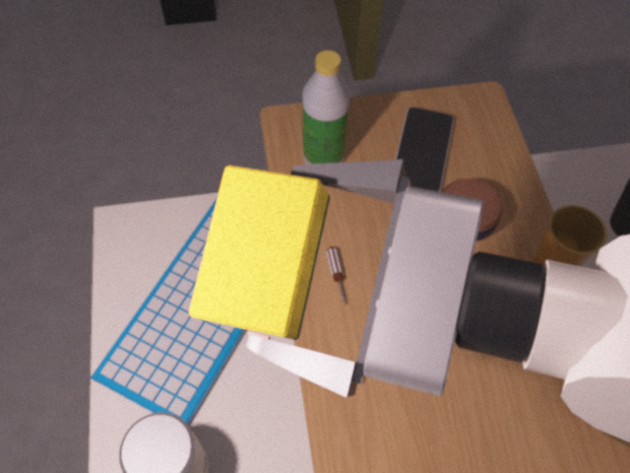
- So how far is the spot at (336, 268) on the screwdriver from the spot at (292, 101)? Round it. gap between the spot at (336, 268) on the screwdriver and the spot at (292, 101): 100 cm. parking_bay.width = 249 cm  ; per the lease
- It's 100 cm.
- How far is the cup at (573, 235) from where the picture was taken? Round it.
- The camera is 68 cm from the cup at (573, 235).
